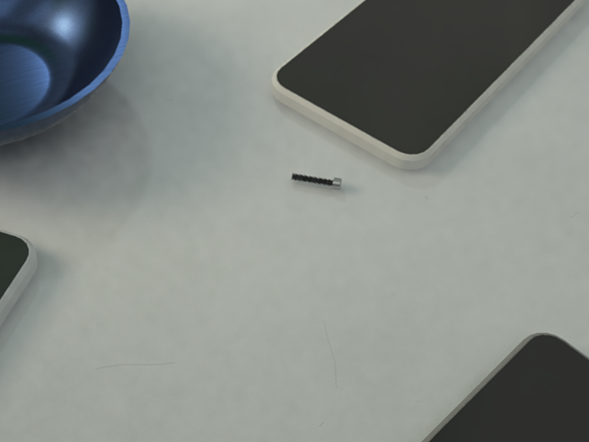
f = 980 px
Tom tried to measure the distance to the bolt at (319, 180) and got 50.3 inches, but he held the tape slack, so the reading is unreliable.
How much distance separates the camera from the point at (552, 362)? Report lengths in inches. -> 12.8 inches
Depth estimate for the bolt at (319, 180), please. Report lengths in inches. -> 14.9 inches
